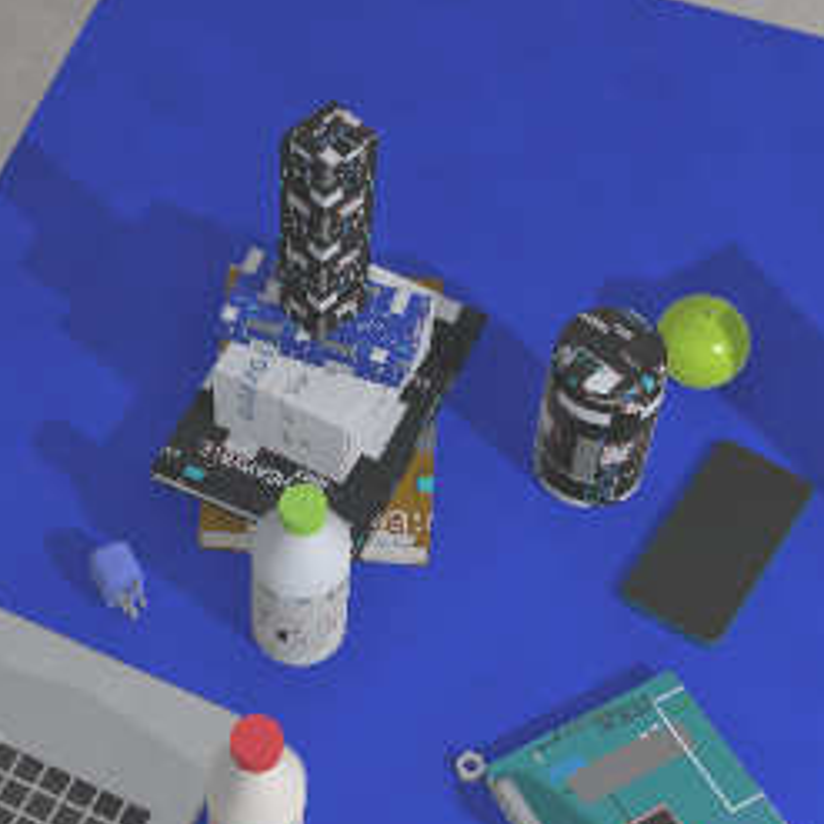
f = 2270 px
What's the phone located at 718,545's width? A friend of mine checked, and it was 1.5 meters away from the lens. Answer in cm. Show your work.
Distance = 150.0 cm (from the question)
Endpoints: (671, 513), (764, 572)
Span in pixels = sqrt((764 - 671)^2 + (572 - 513)^2) = 110 px
Actual span = distance * span in pixels / focal length = 150.0 * 110 / 2270 = 7.3 cm
